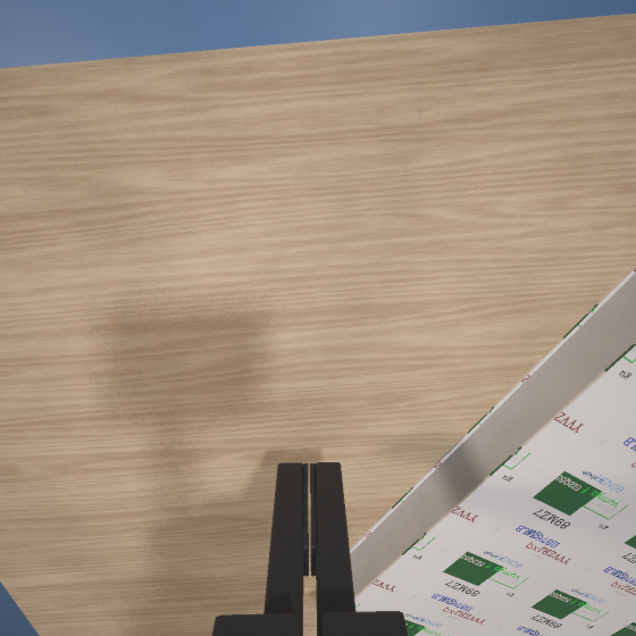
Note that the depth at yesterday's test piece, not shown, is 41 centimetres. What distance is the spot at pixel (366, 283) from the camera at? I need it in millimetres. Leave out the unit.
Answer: 139
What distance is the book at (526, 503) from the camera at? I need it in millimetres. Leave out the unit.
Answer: 155
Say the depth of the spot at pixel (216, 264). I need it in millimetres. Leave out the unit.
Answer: 135
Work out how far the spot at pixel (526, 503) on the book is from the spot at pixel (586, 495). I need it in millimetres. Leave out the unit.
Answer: 24
